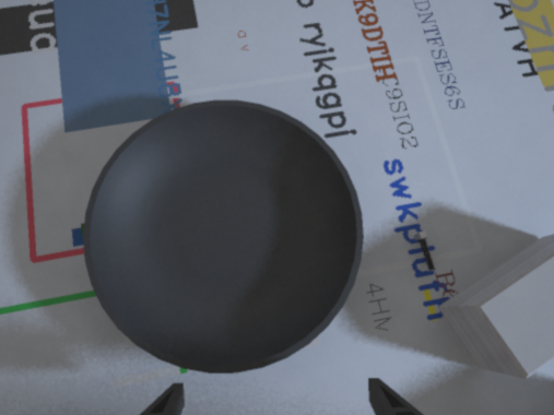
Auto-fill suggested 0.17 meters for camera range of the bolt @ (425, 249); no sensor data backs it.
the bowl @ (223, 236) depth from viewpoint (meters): 0.194
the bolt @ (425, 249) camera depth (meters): 0.2
